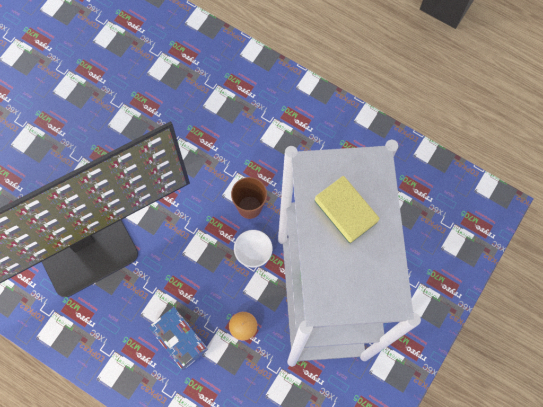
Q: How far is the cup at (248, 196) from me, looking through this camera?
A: approximately 192 cm
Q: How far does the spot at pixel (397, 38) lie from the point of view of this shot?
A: approximately 304 cm
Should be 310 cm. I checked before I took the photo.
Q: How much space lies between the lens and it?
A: 310 cm
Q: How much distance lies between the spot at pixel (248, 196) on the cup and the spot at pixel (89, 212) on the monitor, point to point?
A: approximately 44 cm
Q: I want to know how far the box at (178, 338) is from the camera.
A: approximately 179 cm
